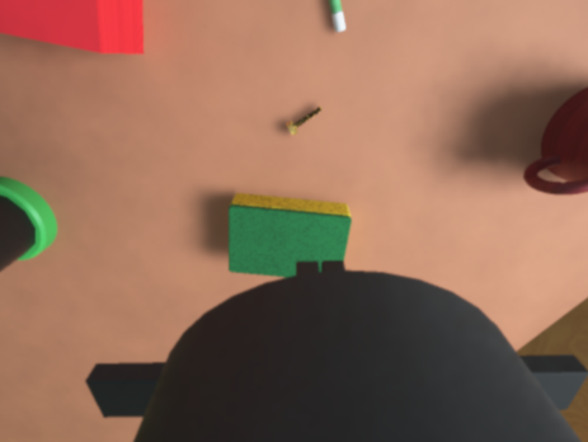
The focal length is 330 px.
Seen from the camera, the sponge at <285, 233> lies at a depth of 12.1 inches.
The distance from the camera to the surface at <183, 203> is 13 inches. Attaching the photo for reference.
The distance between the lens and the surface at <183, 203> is 13 inches.
